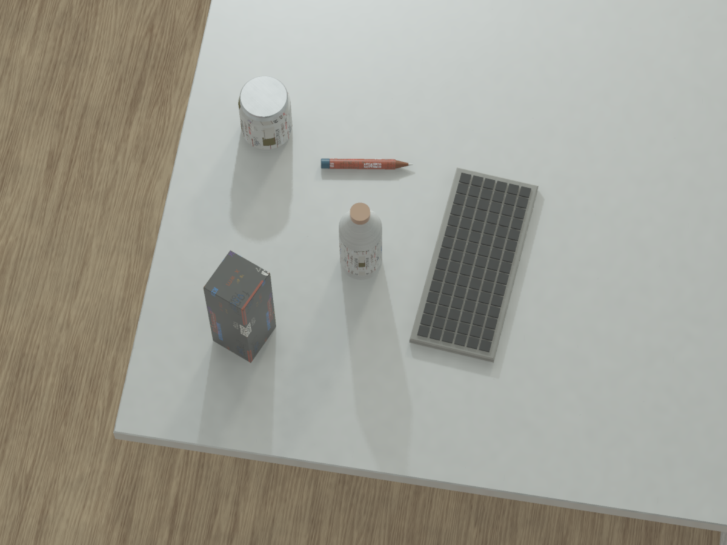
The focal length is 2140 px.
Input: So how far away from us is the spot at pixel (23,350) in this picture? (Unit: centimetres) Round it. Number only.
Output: 412
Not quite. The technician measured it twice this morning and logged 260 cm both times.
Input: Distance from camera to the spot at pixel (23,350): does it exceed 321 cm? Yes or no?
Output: No.
